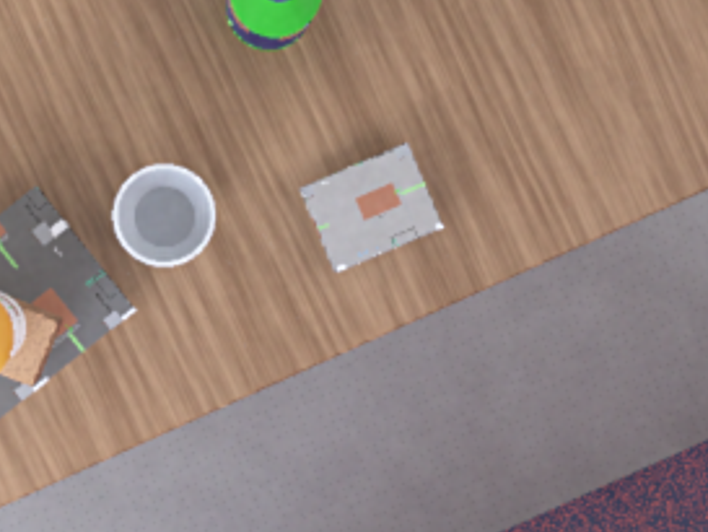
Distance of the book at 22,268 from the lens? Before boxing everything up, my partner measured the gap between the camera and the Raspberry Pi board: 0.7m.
1.55m
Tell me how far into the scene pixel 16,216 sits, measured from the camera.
1.55m
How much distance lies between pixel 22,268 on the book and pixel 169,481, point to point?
0.71m
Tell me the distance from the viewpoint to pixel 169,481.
2.22m
